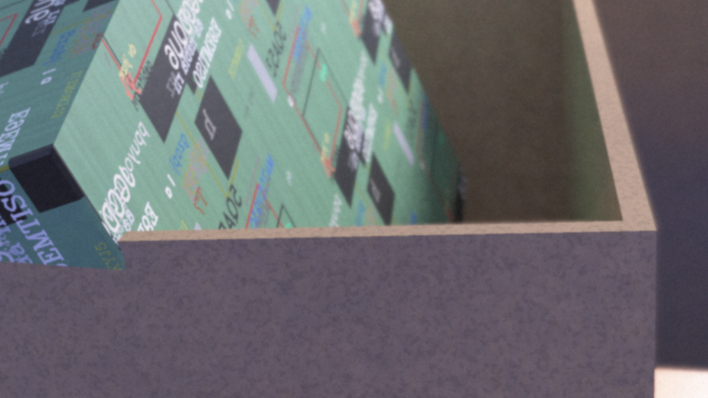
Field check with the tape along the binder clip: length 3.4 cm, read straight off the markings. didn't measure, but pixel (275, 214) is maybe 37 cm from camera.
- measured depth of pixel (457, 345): 27 cm
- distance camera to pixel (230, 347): 27.4 cm
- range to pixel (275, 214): 34.2 cm
